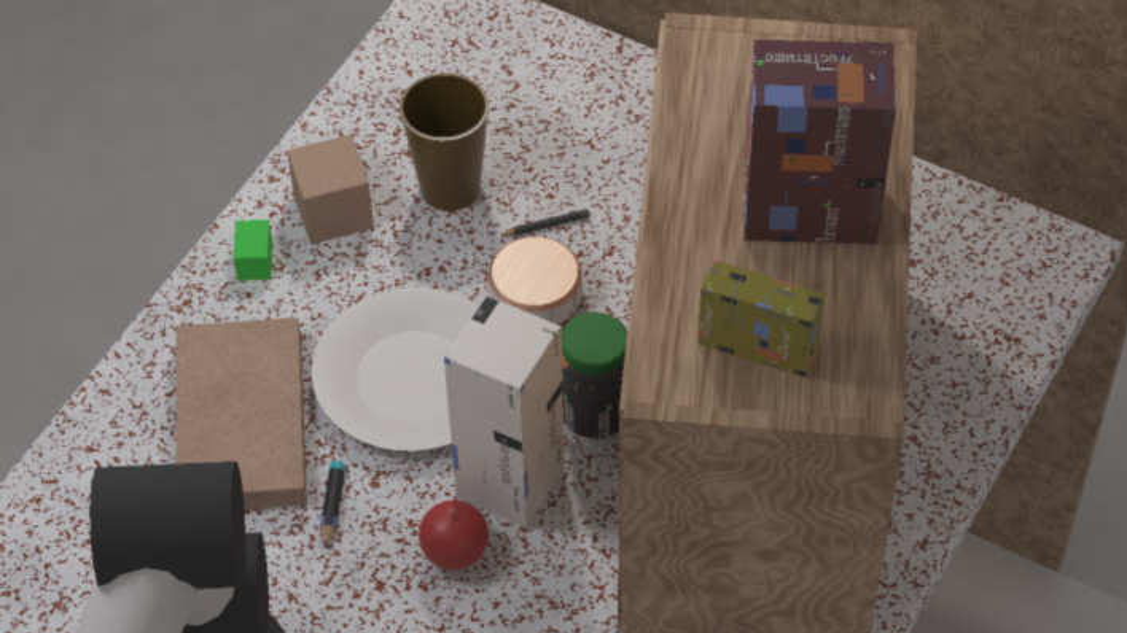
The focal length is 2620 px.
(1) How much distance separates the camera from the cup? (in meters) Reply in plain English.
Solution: Relative to the camera, the cup sits at a depth of 2.45 m.
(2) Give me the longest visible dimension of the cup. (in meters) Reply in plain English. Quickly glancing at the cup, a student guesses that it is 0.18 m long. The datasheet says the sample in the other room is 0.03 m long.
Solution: The overall length of the cup works out to 0.13 m.
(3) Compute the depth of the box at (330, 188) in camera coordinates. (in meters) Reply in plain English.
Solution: The distance from the camera to the box at (330, 188) is 2.38 m.
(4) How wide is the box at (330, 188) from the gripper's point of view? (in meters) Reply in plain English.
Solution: Measured across, the box at (330, 188) comes to 0.07 m.
